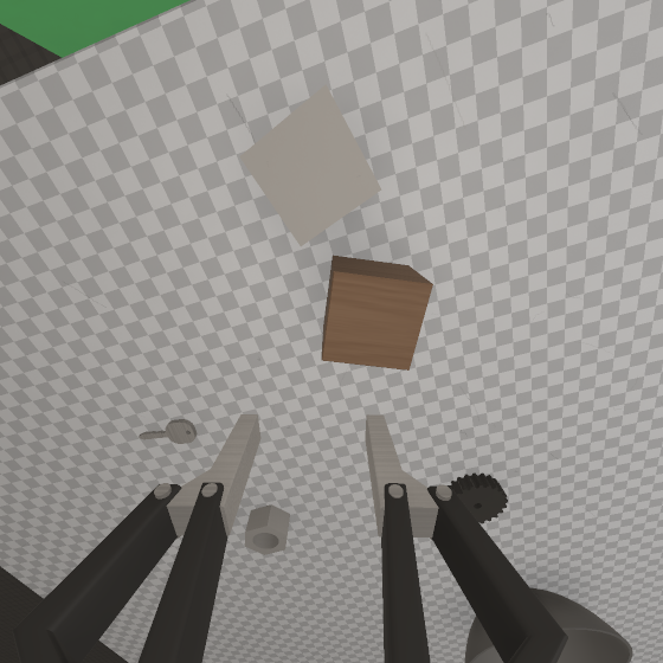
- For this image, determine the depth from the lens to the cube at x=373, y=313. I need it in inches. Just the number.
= 5.7
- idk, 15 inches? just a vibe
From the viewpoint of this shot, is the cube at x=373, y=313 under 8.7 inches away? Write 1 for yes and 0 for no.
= 1
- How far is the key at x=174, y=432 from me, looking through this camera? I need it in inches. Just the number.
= 9.2
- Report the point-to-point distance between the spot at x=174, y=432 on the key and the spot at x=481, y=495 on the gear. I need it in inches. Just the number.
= 10.6
